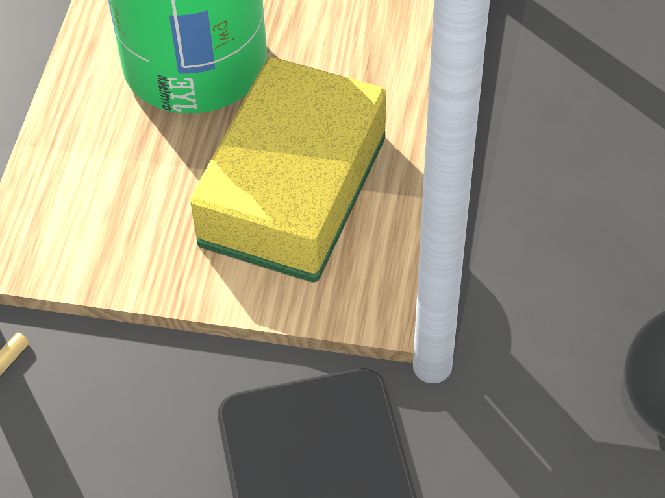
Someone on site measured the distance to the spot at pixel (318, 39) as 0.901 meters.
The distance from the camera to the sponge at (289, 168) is 0.783 meters.
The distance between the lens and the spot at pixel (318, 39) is 0.901 meters.
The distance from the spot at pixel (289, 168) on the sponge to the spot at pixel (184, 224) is 0.078 meters.
